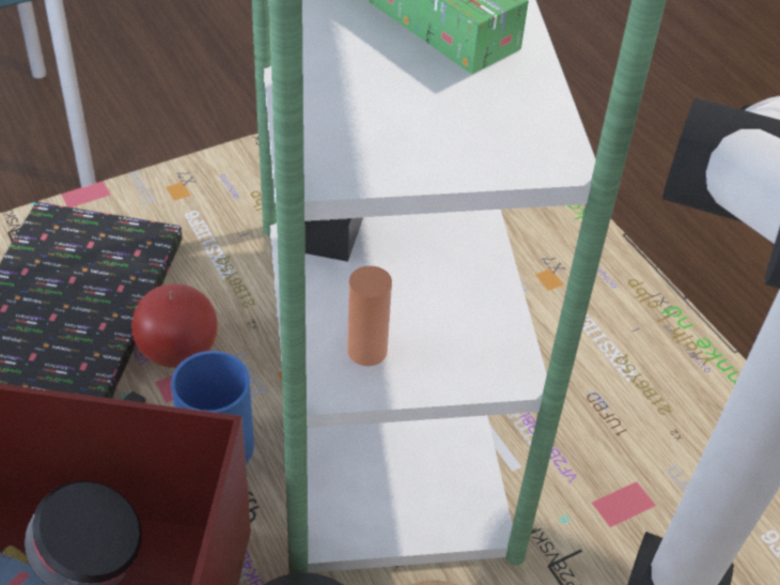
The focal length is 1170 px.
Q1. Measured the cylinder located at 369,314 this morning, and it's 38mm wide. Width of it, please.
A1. 38mm

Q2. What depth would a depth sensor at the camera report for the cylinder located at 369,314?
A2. 1086mm

